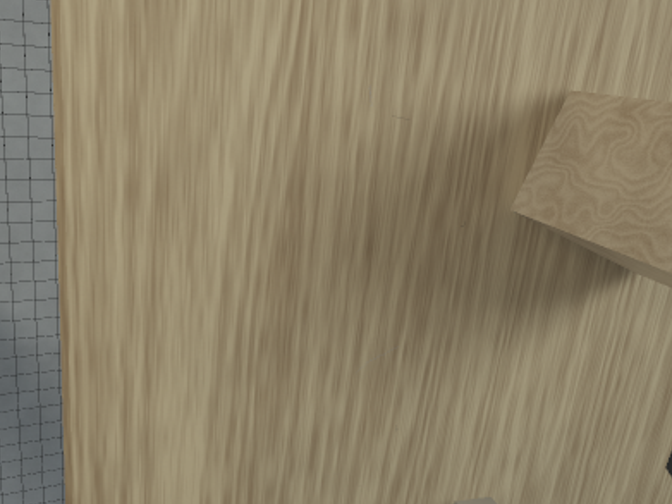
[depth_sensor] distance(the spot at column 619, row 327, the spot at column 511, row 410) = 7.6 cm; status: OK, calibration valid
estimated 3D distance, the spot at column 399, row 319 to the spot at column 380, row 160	7.3 cm.
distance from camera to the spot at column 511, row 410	31.9 cm.
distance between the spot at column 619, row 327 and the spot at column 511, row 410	7.6 cm.
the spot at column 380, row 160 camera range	23.7 cm.
